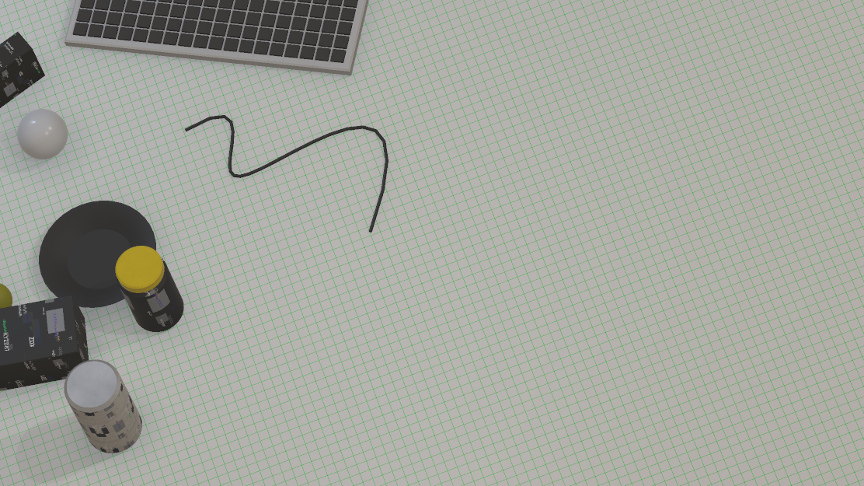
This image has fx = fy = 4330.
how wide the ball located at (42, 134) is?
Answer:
It's about 0.2 ft across.
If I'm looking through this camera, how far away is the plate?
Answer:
It's about 16.8 ft away.
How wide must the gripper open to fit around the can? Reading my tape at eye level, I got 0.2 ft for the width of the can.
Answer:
It's 0.2 ft, as stated.
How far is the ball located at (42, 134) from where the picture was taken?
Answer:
That's 15.8 ft.
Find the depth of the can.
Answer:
Depth: 15.1 ft.
